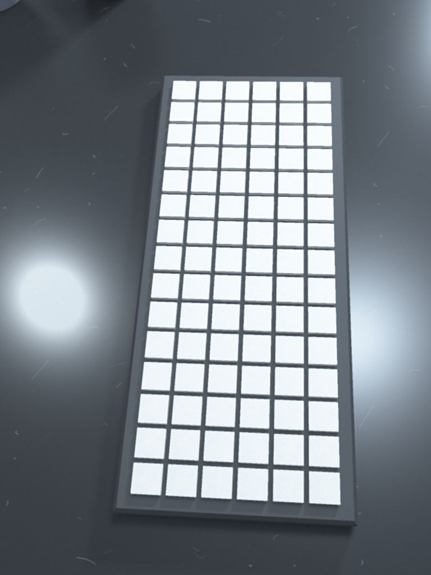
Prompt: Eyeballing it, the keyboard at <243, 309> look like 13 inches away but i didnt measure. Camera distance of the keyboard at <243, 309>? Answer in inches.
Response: 14.9 inches

